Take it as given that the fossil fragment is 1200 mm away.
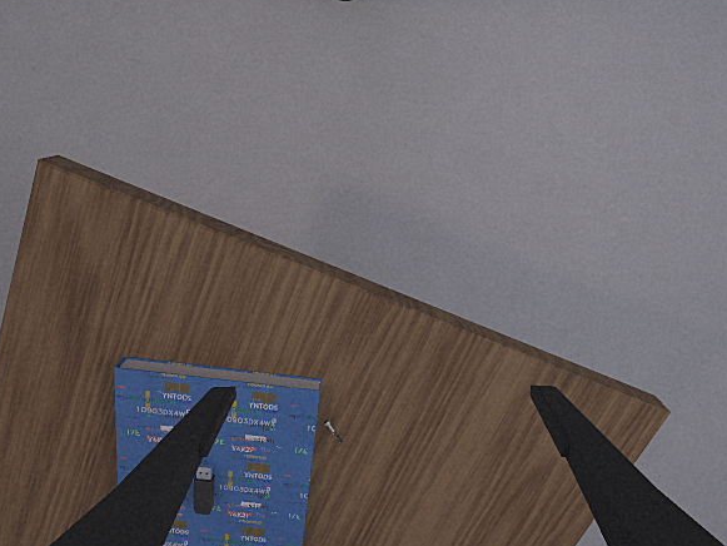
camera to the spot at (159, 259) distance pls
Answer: 408 mm
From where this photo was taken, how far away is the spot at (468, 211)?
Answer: 1019 mm
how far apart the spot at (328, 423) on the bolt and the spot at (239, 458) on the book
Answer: 81 mm
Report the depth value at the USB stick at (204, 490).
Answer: 446 mm
